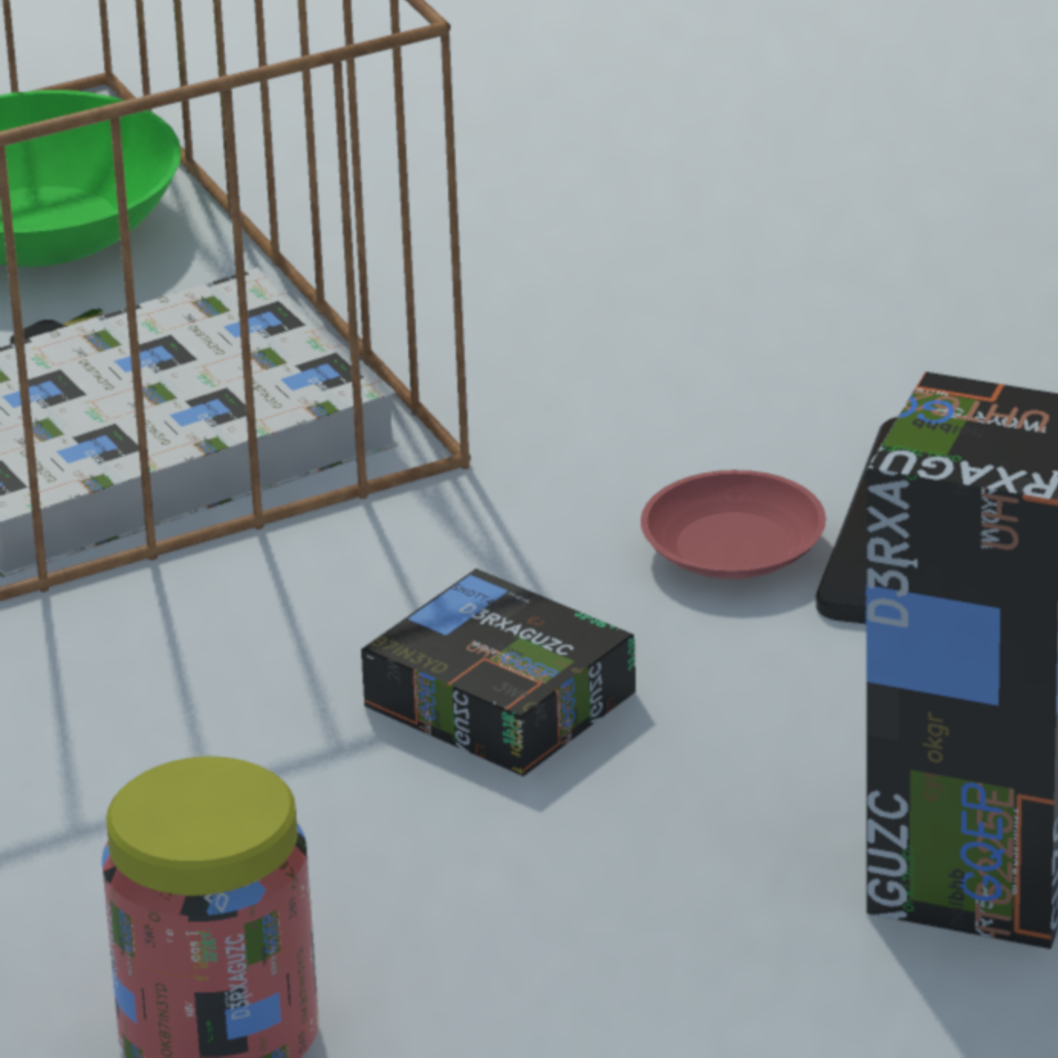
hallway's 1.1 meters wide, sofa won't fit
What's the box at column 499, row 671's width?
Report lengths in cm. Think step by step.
Distance from the camera ≈ 203.6 cm
Endpoints: (393, 625), (603, 716)
Apparent span = √((603 - 393)² + (716 - 625)²) = 229 px
Focal length ≈ 5140 px
Physical span = distance from the camera · apparent span / focal length = 203.6 · 229 / 5140 = 9.1 cm
